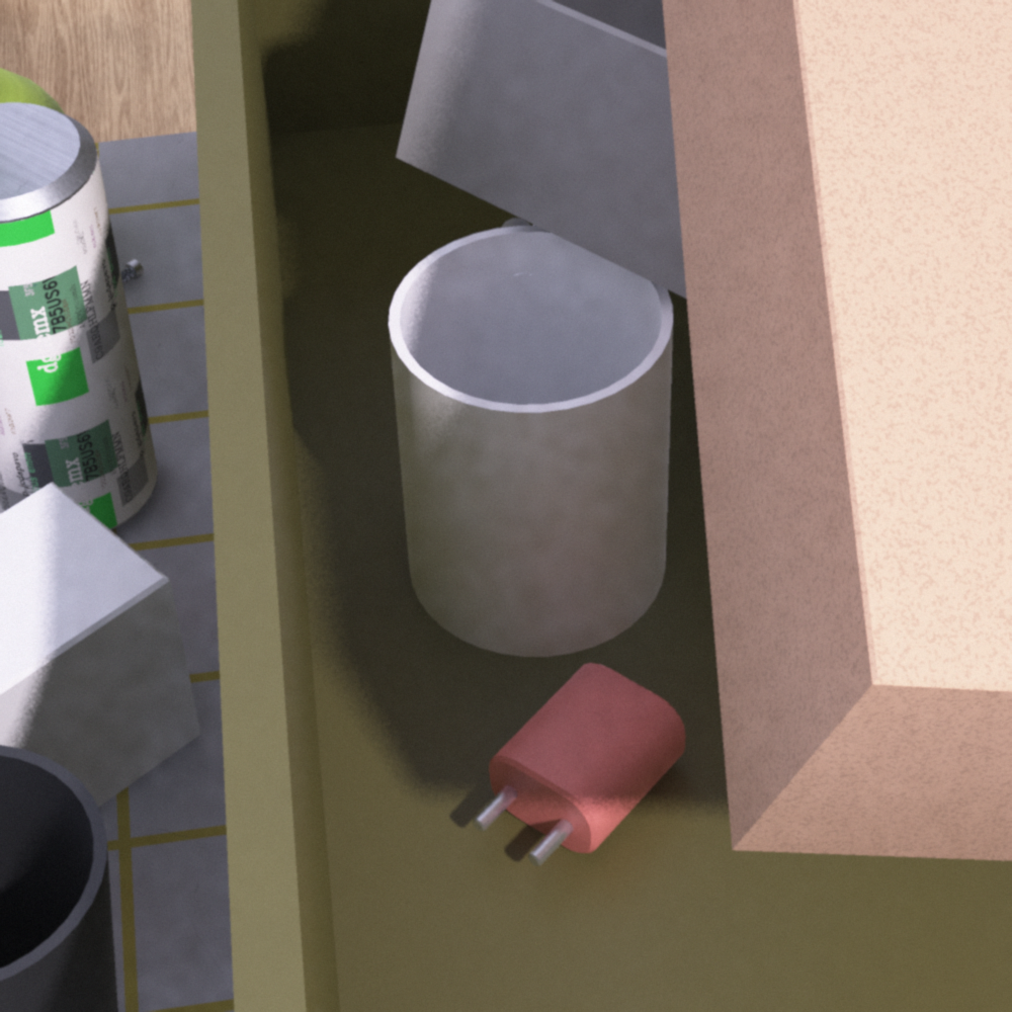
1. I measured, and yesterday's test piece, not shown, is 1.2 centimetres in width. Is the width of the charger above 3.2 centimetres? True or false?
True
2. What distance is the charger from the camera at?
62.2 centimetres
